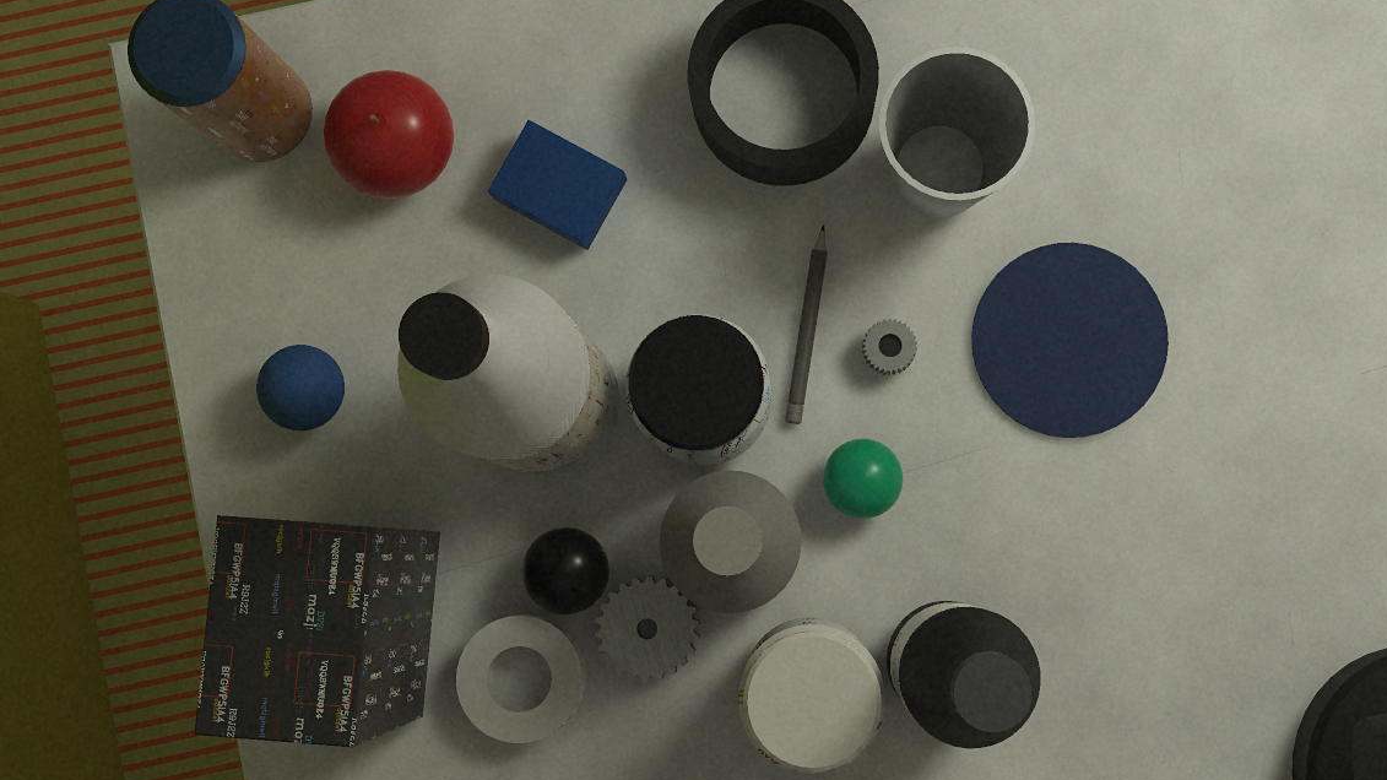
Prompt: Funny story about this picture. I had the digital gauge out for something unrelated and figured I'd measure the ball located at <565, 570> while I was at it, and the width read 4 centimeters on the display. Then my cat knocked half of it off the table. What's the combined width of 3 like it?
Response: Going by the figure you gave, it's 12 centimeters.

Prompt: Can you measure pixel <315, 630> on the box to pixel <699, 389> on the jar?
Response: I get 19.1 centimeters.

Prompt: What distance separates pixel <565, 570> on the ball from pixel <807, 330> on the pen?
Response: Straight line: 16.3 centimeters.

